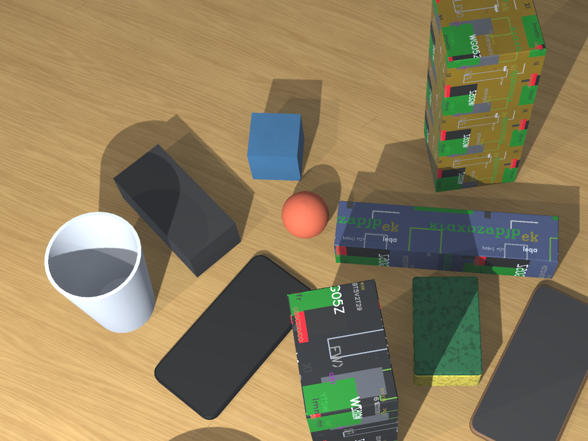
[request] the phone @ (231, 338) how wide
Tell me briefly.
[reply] The physical width of the phone @ (231, 338) comes out to 0.07 m.
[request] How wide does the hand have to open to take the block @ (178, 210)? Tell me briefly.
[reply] The physical width of the block @ (178, 210) comes out to 0.057 m.
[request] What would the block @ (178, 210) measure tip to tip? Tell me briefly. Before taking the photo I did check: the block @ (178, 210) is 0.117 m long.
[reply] The span of the block @ (178, 210) along its longest direction is 0.117 m.
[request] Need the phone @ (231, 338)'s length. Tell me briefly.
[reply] The span of the phone @ (231, 338) along its longest direction is 0.144 m.
